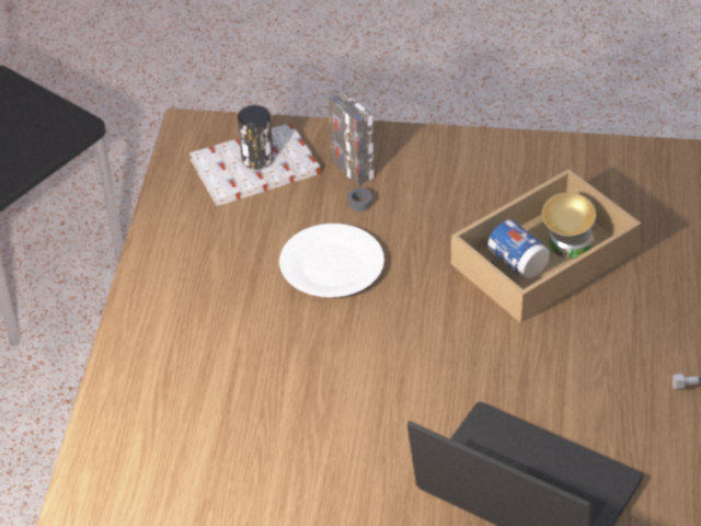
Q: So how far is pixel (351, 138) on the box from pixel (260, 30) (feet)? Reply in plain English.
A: As the crow flies, pixel (351, 138) on the box to pixel (260, 30) is 6.3ft.
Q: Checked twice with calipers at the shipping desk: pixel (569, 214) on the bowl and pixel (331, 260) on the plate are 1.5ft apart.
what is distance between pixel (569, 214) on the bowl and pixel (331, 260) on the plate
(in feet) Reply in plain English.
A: The vector from pixel (569, 214) on the bowl to pixel (331, 260) on the plate has a length of 1.5ft.
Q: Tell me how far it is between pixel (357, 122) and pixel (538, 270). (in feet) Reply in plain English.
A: Pixel (357, 122) and pixel (538, 270) are 1.5ft apart.
